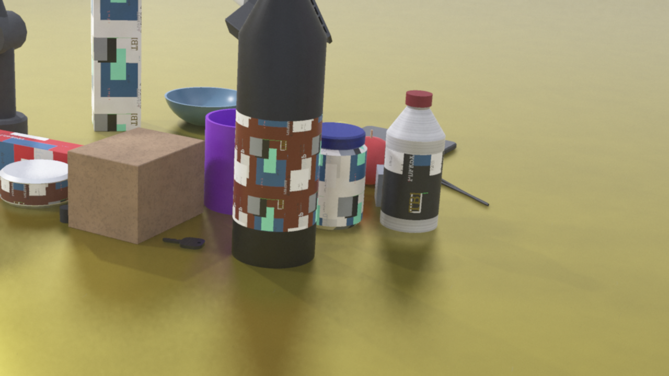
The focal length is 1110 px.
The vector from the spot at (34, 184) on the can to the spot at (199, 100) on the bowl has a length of 0.503 m.
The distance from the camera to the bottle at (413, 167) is 1.239 m.
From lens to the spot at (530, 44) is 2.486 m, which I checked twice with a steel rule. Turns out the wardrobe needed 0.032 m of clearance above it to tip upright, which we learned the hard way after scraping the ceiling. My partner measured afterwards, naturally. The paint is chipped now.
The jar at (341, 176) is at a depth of 1.231 m.
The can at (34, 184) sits 1.253 m from the camera.
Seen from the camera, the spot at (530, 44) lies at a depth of 2.486 m.
